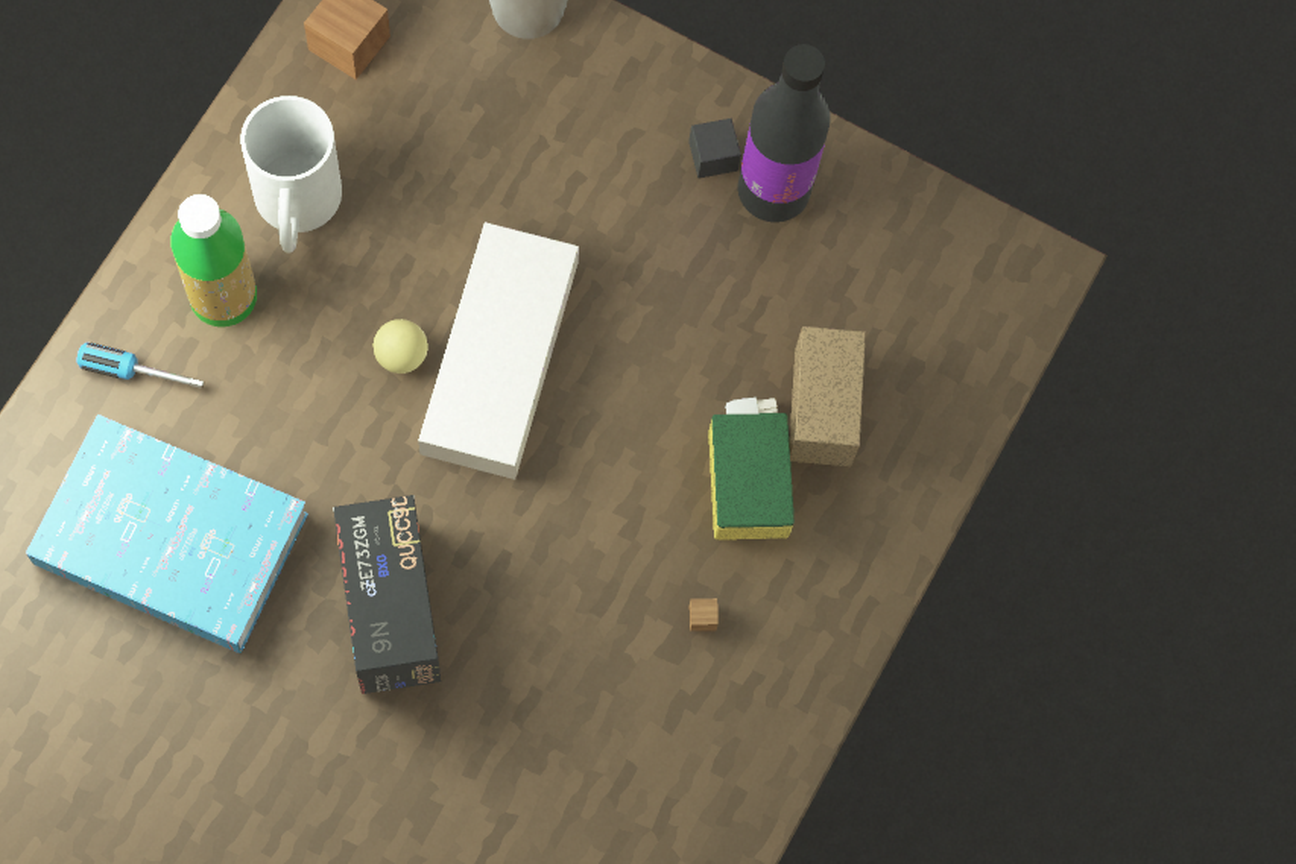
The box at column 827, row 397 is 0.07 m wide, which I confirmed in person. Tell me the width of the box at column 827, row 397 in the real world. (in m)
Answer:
0.07
